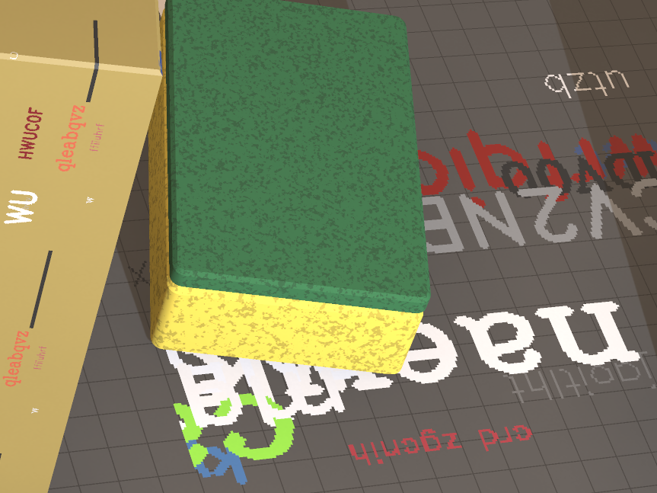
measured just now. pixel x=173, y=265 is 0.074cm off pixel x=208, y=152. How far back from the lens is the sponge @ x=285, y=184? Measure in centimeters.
Approximately 71.6cm.
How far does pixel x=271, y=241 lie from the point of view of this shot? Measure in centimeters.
Roughly 70.3cm from the viewpoint.
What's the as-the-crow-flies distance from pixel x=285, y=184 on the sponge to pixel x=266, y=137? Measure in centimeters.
Straight line: 1.6cm.
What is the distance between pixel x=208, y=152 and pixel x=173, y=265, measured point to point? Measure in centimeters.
About 3.8cm, going by the photo. Is 0.074cm a typo?
